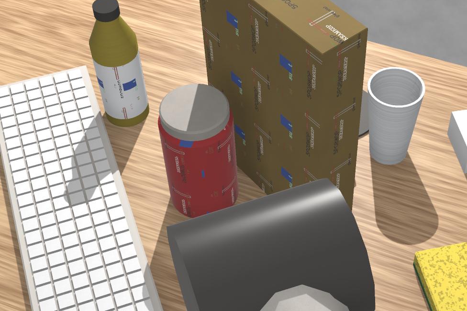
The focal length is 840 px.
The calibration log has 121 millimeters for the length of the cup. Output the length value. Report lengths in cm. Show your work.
Physical span ≈ 12.1 cm (given)
No estimate is needed, so the answer is 12.1 cm.
